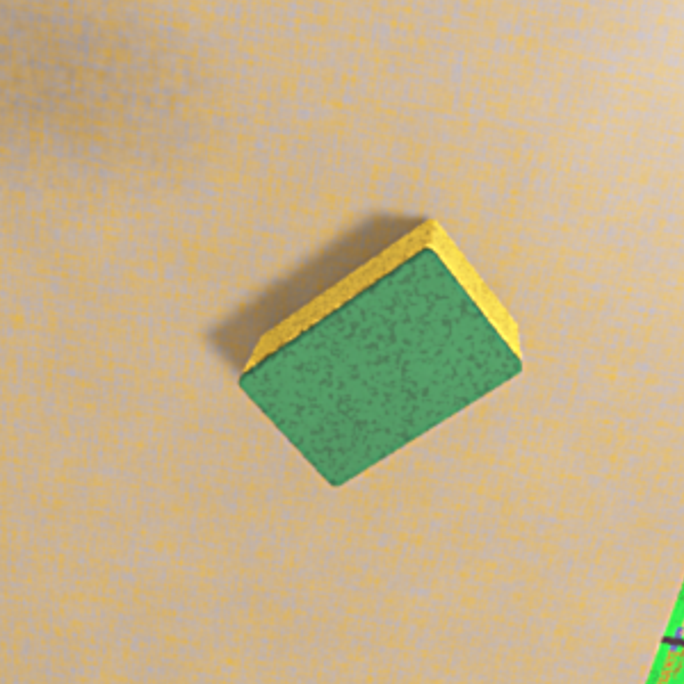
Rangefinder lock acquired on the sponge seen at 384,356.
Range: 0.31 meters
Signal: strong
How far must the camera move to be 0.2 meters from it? 0.11 meters
